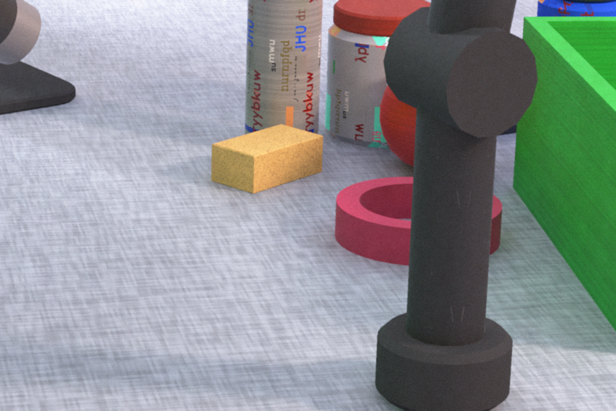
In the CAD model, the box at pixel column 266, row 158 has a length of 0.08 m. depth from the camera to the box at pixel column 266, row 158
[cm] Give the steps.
True span: about 8.0 cm (given)
Edges: (211, 175), (322, 143)
Apparent span = sqrt((322 - 211)^2 + (175 - 143)^2) = 116 px
Focal length: about 2090 px
Depth = focal length * true span / apparent span = 2090 * 8.0 / 116 = 144.1 cm
